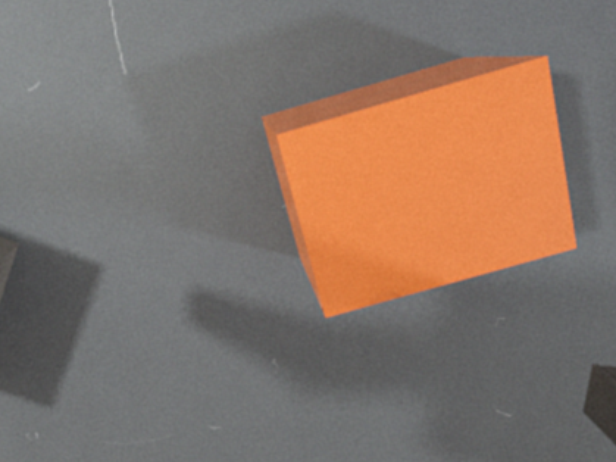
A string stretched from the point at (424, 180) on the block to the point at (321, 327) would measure 6.1 cm.
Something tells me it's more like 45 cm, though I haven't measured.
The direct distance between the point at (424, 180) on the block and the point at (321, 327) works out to 6.1 cm.
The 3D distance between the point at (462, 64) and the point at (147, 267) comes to 8.7 cm.
